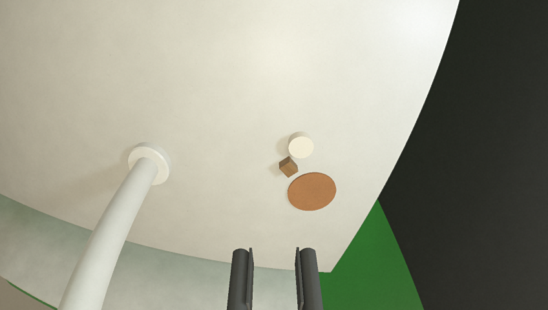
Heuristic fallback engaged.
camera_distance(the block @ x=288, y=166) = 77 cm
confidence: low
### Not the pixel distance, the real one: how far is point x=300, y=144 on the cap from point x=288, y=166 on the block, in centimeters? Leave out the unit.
4.8

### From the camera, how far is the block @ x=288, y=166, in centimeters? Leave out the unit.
45.1

